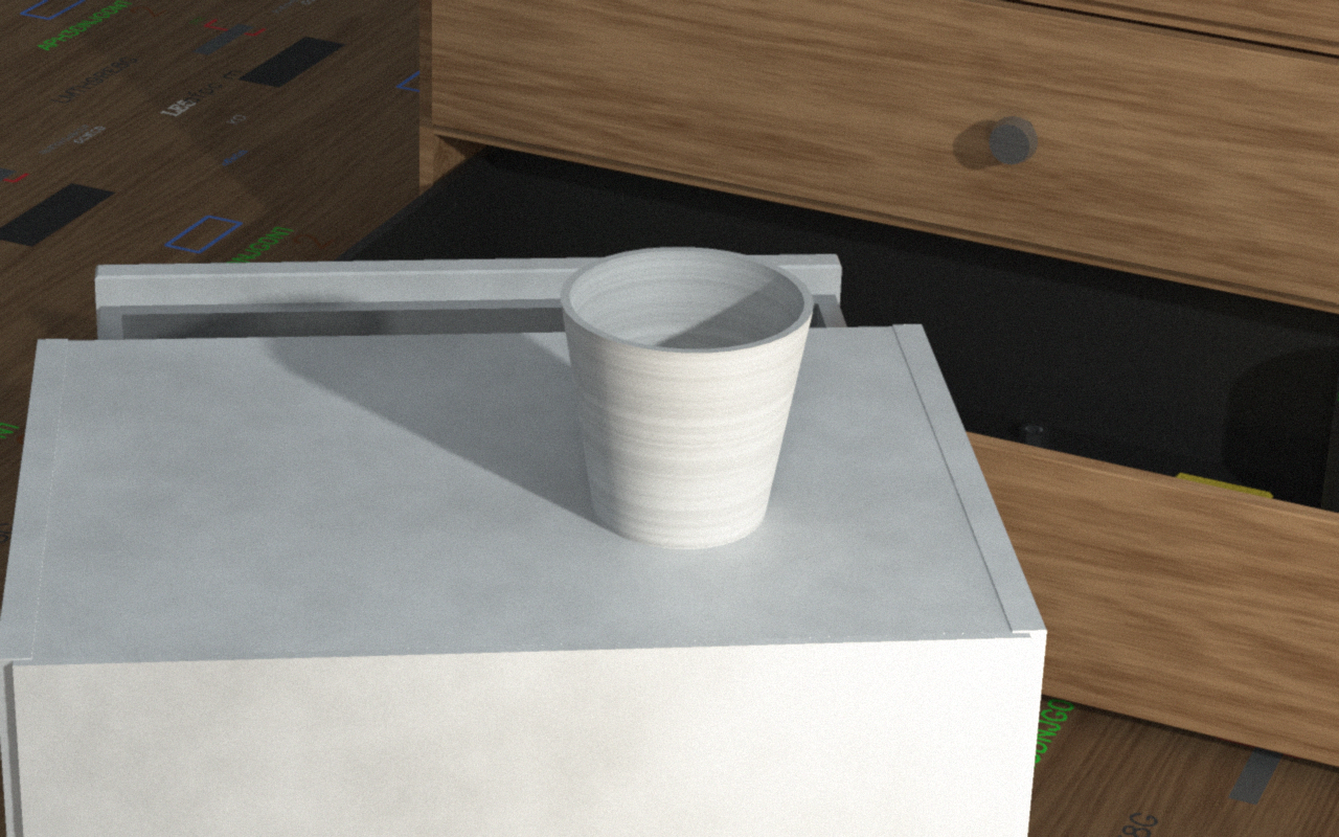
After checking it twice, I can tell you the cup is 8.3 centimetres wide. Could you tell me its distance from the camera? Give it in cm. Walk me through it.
Real size = 8.3 cm (from the question)
Edges: (579, 413), (795, 380)
Apparent size = sqrt((795 - 579)**2 + (413 - 380)**2) = 219 px
Focal length ~ 3390 px
Distance = focal length * real size / apparent size = 3390 * 8.3 / 219 = 128.5 cm
